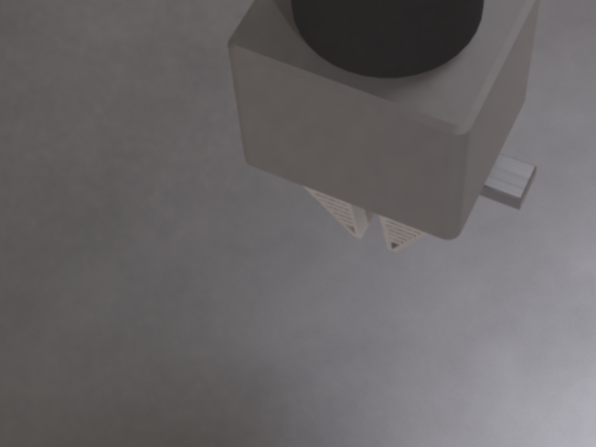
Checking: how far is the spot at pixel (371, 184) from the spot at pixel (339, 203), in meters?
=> 0.047
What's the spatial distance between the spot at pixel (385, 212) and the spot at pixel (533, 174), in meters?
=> 0.046
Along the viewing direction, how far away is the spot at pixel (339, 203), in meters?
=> 0.423
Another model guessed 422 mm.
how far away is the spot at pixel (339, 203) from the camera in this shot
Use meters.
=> 0.423
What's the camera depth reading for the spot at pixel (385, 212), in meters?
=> 0.386
